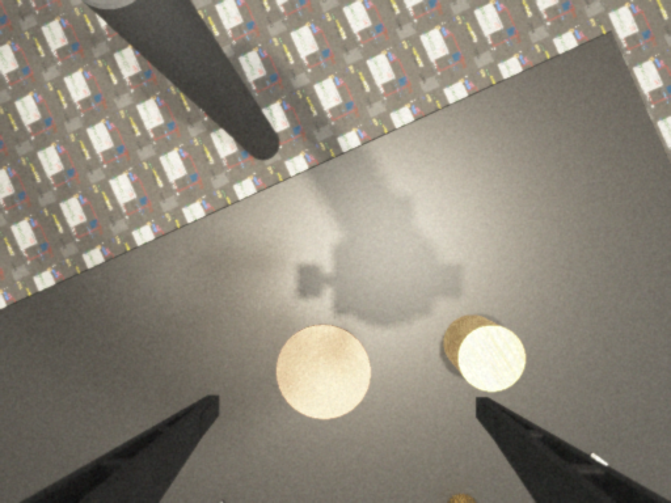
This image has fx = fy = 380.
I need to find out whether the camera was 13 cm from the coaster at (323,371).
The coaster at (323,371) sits 37 cm from the camera.
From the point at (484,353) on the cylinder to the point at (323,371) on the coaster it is 15 cm.
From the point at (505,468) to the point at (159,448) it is 39 cm.
